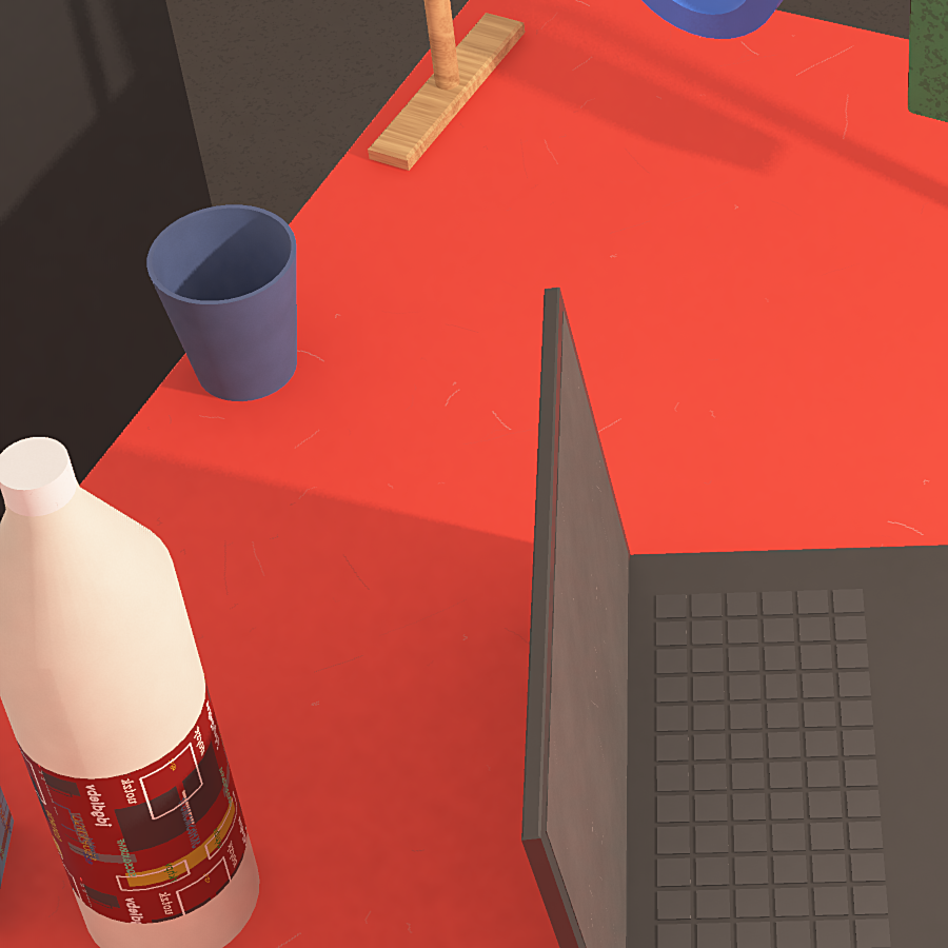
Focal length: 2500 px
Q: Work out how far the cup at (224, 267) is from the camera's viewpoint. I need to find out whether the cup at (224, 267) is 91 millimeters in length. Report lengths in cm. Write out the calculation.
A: Physical size ≈ 11.3 cm
Edges: (221, 205), (221, 398)
Size in pixels = 398 - 205 = 193 px
Distance from the camera = focal length · physical size / size in pixels = 2500 · 11.3 / 193 = 146.4 cm
